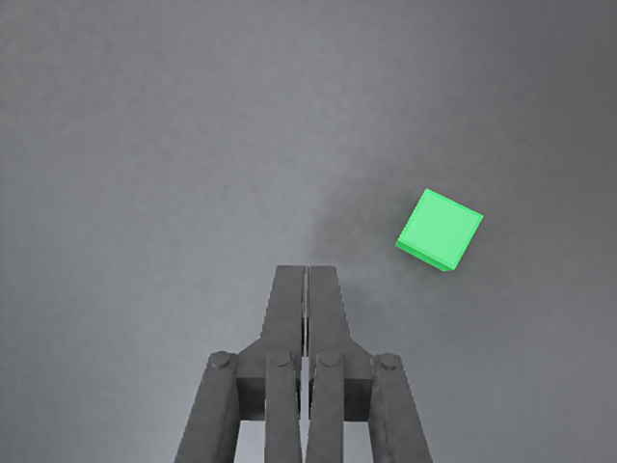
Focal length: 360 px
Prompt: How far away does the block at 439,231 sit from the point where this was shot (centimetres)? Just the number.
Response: 13.2

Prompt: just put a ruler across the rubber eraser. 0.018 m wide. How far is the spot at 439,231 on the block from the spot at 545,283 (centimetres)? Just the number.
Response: 5.2

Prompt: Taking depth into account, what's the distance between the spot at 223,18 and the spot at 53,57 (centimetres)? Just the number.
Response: 9.9

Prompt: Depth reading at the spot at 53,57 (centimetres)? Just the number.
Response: 20

